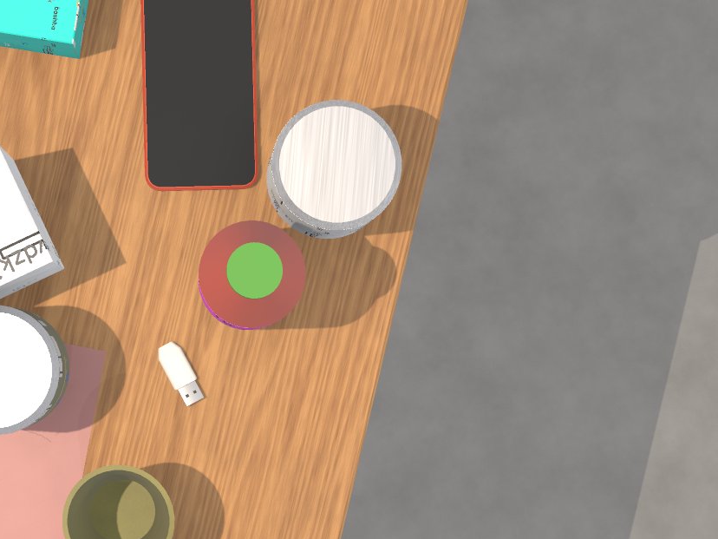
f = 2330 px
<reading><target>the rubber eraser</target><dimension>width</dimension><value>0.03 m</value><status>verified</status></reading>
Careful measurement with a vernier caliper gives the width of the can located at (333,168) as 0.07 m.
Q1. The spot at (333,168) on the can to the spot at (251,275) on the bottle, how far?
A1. about 0.11 m

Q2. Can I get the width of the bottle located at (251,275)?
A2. about 0.06 m

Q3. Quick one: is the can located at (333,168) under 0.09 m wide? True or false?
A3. true

